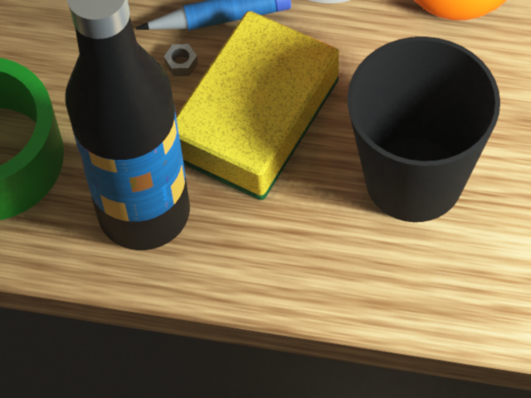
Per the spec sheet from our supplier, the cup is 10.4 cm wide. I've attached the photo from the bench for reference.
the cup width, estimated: 10.4 cm
